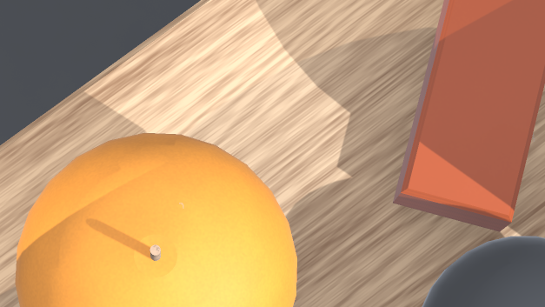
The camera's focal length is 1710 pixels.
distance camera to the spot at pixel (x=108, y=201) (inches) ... 16.5
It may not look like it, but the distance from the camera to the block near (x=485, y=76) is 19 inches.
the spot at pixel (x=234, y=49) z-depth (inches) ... 19.7
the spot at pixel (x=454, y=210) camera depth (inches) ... 18.9
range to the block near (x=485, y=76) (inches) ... 19
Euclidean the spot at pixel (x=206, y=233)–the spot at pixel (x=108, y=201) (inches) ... 1
